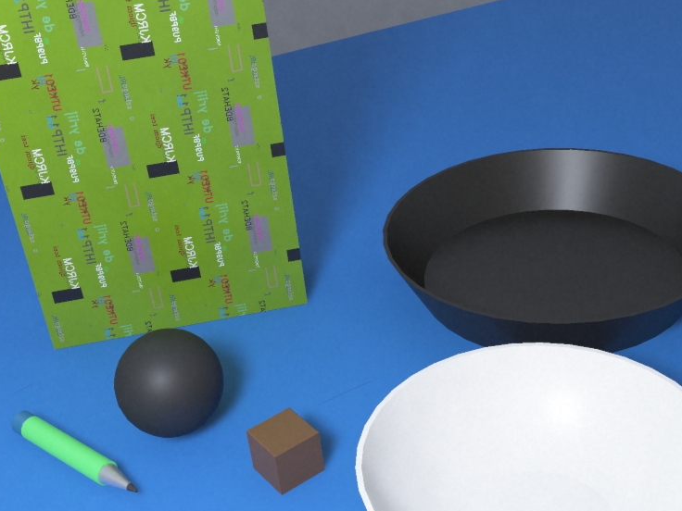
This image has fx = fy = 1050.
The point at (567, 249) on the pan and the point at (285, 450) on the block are 301mm apart.
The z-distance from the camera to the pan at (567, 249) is 779mm.
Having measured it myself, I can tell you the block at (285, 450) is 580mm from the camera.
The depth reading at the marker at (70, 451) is 622mm.
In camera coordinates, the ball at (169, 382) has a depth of 606mm.
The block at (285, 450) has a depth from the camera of 580mm.
